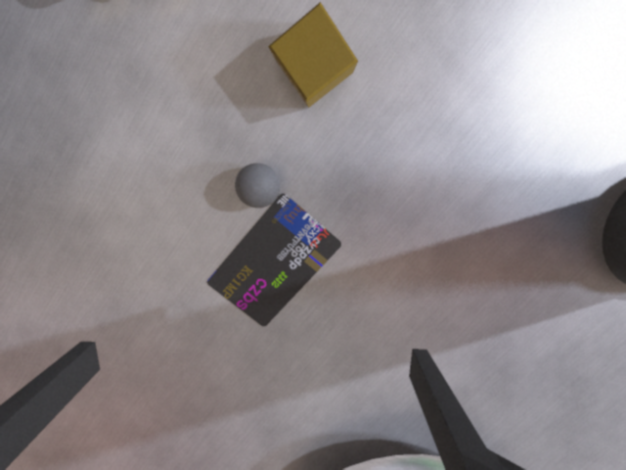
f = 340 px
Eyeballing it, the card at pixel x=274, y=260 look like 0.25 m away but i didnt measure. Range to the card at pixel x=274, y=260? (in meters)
0.23 m
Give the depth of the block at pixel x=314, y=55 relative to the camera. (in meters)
0.17 m
